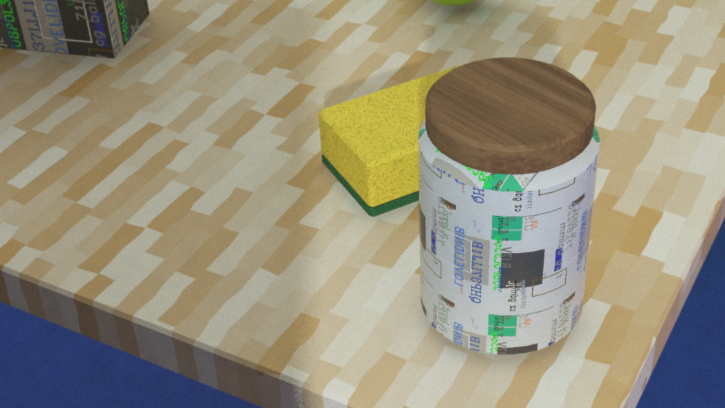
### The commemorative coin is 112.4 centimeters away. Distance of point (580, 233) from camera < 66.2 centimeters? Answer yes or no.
yes

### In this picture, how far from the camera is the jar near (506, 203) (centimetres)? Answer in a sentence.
The jar near (506, 203) sits about 48.3 centimeters away.

